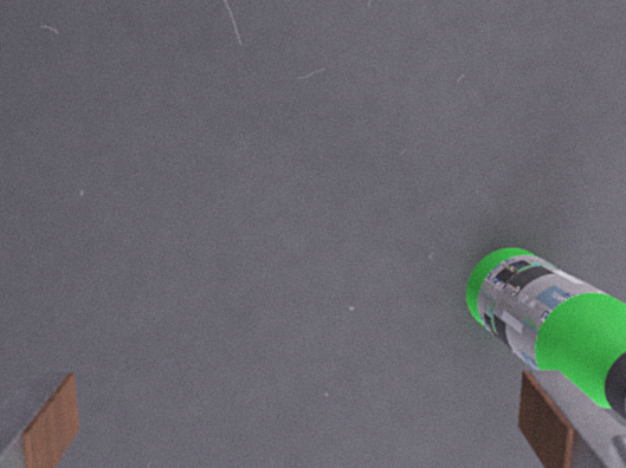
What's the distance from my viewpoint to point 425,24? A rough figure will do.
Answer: 33 cm
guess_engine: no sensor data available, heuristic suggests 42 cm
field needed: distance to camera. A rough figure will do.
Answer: 33 cm
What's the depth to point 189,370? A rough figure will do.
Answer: 35 cm
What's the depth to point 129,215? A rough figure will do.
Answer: 32 cm
